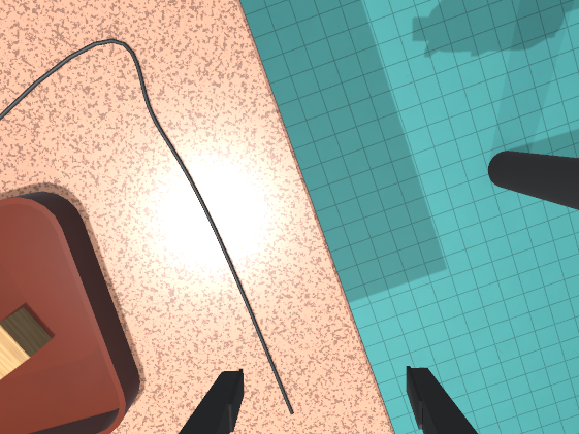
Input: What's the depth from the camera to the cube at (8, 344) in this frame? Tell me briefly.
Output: 15 inches, roughly.
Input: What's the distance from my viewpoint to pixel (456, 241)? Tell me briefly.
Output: 47 inches or so.
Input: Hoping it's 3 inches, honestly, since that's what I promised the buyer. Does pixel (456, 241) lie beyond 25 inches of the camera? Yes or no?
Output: Yes
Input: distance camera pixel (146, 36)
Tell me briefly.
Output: About 15 inches from the camera.
